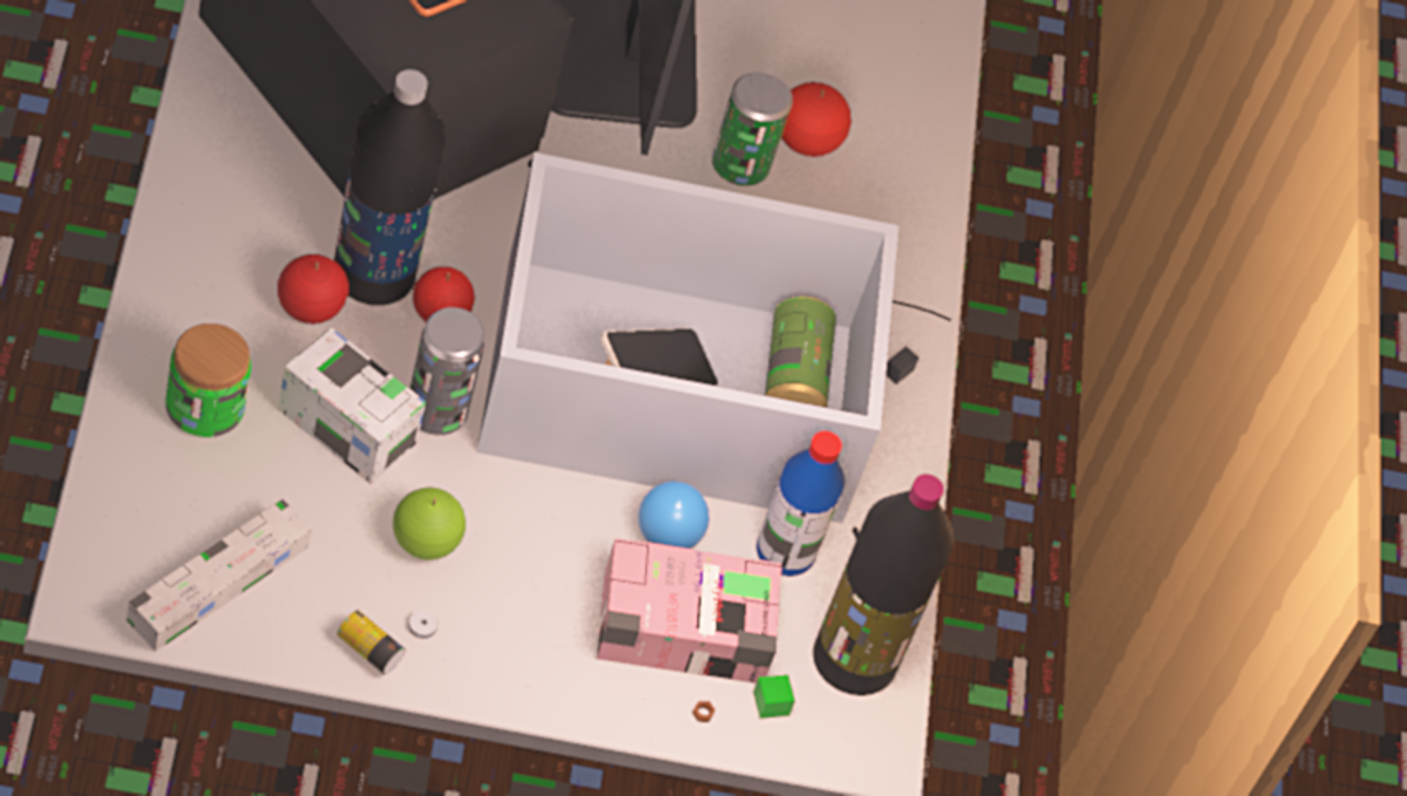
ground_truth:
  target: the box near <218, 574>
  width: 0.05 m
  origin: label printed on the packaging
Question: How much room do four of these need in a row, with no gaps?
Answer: 0.2 m

